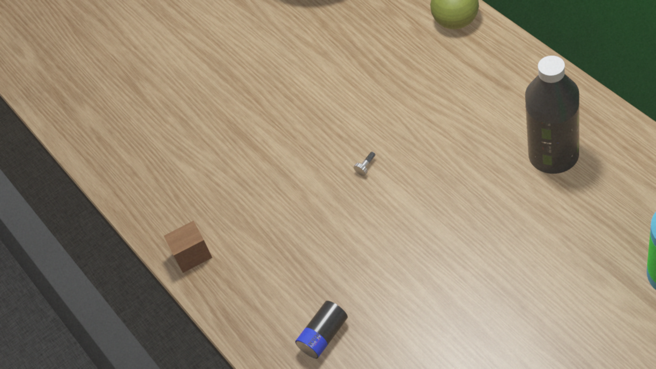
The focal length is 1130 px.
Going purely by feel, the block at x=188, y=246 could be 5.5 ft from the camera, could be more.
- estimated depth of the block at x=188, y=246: 4.6 ft
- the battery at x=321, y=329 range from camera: 4.3 ft
